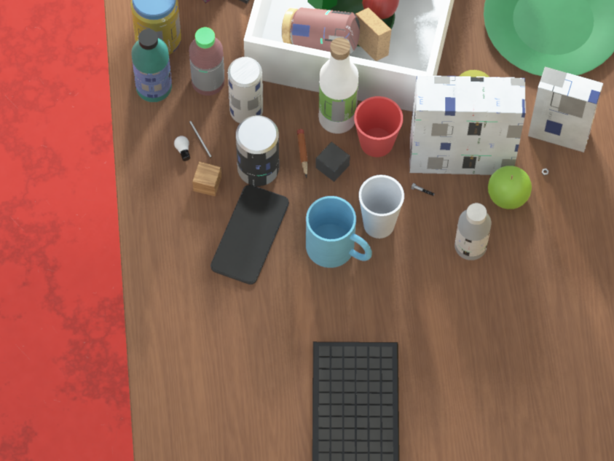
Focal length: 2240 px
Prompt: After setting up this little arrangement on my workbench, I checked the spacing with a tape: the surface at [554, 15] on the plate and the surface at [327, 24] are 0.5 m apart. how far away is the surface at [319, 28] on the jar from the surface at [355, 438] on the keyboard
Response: Straight line: 0.82 m.

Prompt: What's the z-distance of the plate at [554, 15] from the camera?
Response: Depth: 4.6 m.

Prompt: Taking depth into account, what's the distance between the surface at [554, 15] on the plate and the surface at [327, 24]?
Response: I get 0.5 m.

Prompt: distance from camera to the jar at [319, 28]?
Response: The depth is 4.43 m.

